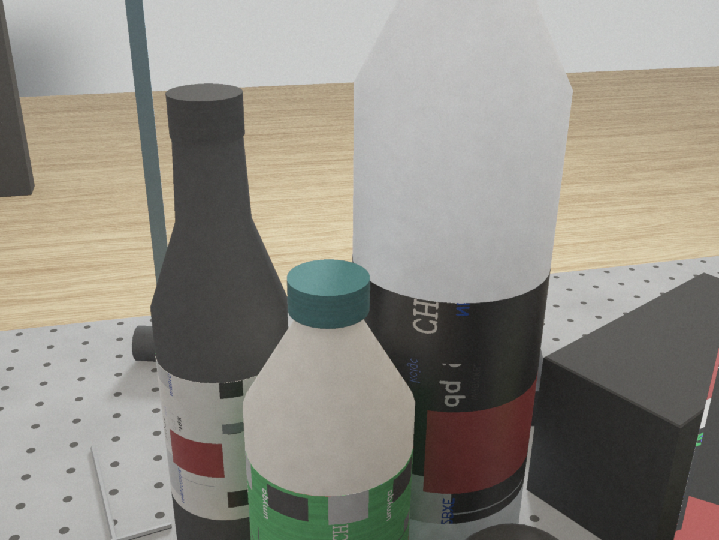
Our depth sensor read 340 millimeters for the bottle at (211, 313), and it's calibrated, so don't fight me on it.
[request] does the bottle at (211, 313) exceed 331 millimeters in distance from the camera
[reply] yes
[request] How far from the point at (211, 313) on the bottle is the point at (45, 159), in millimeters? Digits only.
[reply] 3602
